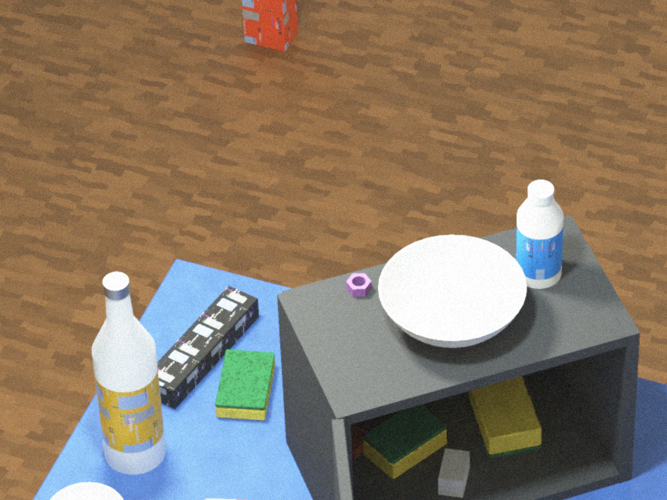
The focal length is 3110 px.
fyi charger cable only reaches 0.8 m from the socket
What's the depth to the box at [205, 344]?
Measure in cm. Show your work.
True size ≈ 5.4 cm
Endpoints: (187, 330), (219, 359)
Size in pixels = √((219 - 187)² + (359 - 330)²) = 43 px
Distance from the camera = focal length · true size / size in pixels = 3110 · 5.4 / 43 = 390.6 cm
